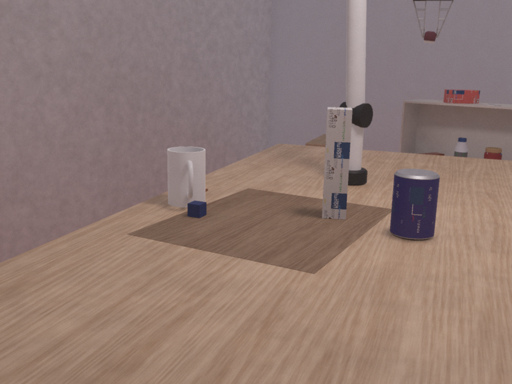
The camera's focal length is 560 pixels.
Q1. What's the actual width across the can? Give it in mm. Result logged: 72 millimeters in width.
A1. 72 millimeters wide.

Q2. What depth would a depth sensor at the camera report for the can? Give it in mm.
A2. The depth is 920 millimeters.

